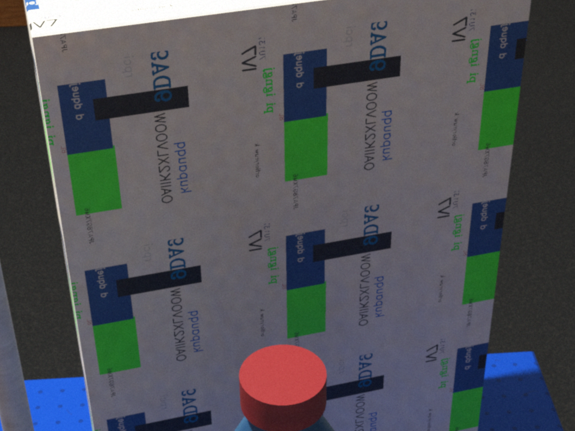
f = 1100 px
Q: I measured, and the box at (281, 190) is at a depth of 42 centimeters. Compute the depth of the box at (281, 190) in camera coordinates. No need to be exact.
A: 42 centimeters
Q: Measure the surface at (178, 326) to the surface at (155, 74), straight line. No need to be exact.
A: approximately 11 centimeters
